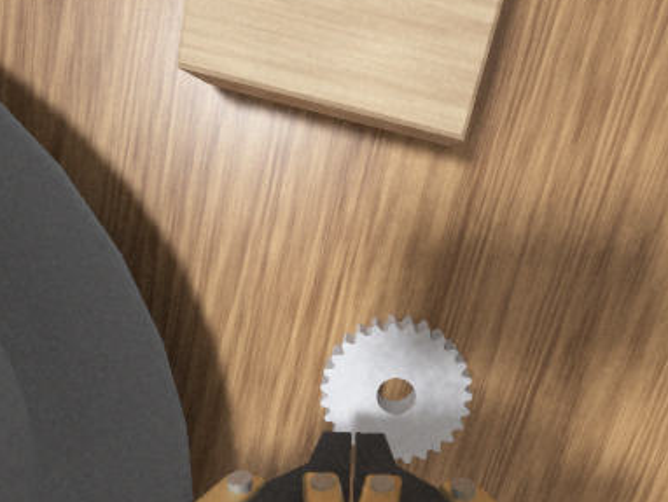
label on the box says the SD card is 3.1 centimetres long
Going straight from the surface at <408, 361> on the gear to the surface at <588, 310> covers 5.2 centimetres.
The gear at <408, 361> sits 13.2 centimetres from the camera.
